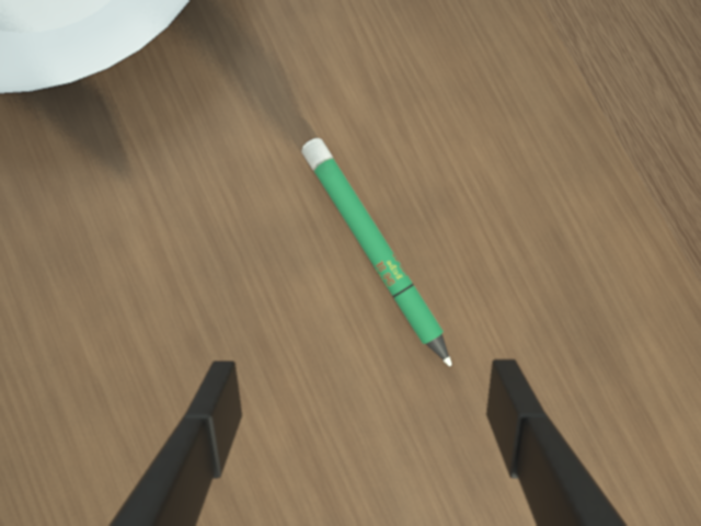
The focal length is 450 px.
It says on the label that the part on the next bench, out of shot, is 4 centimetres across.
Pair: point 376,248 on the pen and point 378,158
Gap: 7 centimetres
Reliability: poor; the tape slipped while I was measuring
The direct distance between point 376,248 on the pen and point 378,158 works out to 5 centimetres.
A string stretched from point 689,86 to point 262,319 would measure 152 centimetres.
